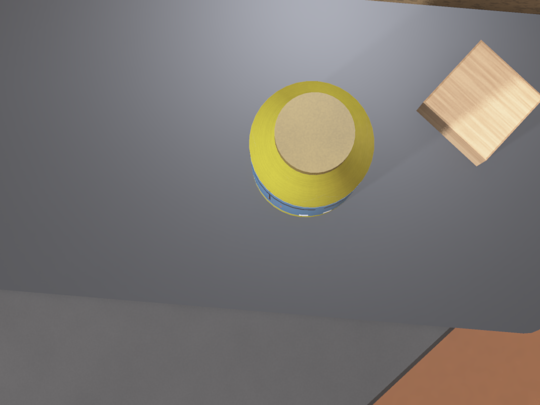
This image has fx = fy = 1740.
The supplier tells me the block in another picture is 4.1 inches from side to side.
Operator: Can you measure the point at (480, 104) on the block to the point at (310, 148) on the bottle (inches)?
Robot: 5.6 inches
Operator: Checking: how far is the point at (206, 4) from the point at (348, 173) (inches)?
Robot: 6.3 inches
